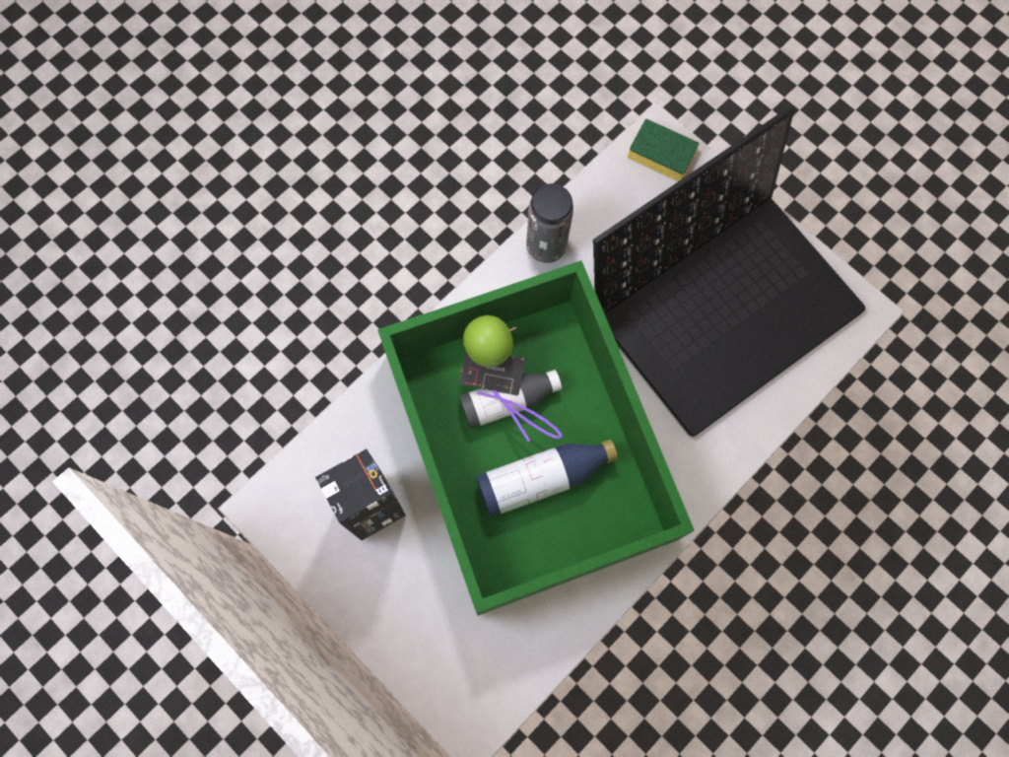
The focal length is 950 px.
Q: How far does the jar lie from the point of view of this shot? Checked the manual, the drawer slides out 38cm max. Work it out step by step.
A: True span ≈ 5.9 cm
Edges: (528, 220), (570, 226)
Span in pixels = √((570 − 528)² + (226 − 220)²) = 42 px
Depth = focal length × true span ÷ span in pixels = 950 × 5.9 ÷ 42 = 133.5 cm
